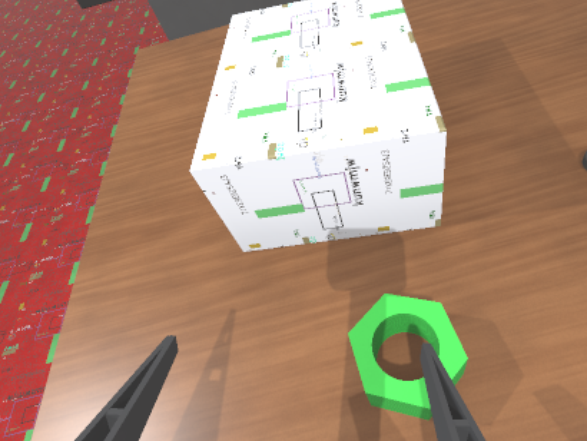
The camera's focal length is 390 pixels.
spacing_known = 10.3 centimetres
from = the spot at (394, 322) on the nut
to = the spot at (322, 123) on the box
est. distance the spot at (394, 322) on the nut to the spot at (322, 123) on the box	10.3 centimetres
